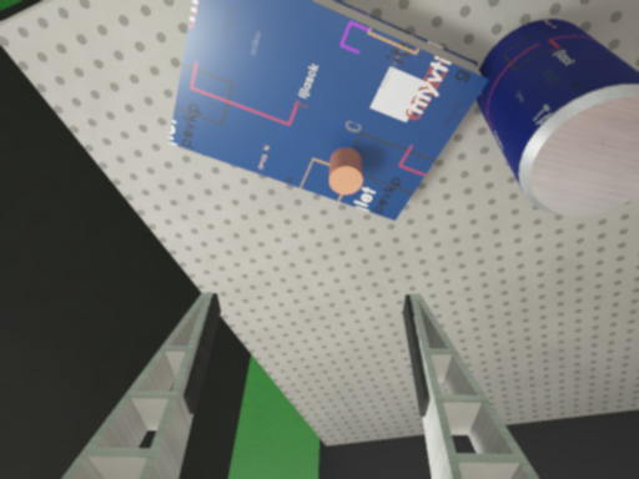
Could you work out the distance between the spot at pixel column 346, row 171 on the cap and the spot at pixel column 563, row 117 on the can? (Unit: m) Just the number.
0.129
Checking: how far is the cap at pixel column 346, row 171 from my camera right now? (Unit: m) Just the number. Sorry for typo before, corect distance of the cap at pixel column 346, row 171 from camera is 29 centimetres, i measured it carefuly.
0.29
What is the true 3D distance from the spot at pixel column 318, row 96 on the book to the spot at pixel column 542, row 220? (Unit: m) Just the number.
0.23
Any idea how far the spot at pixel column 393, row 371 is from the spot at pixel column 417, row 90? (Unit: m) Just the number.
0.376
